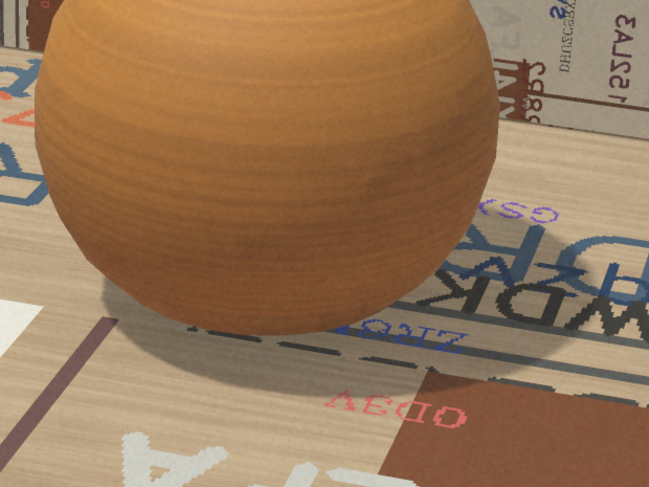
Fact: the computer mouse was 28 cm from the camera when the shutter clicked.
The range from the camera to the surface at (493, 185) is 48 cm.
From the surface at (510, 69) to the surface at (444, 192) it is 12 cm.
